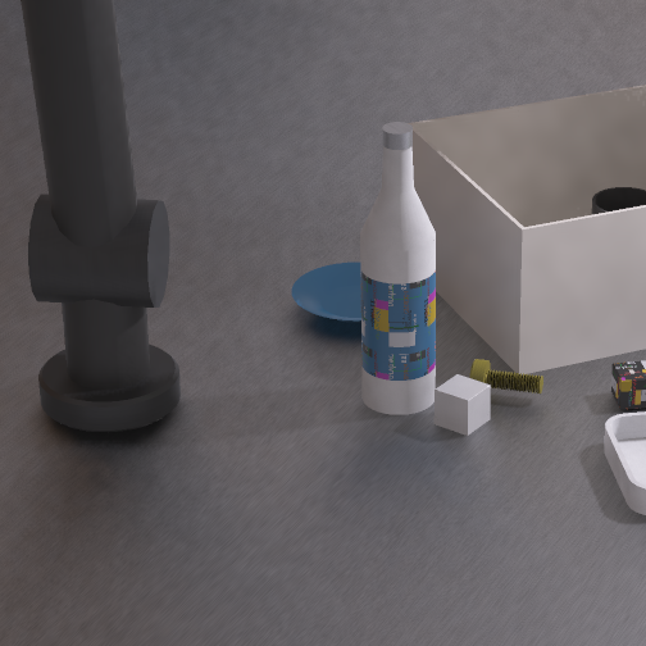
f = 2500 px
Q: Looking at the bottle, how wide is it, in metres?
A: 0.07
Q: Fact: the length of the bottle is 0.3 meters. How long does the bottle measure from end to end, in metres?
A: 0.3
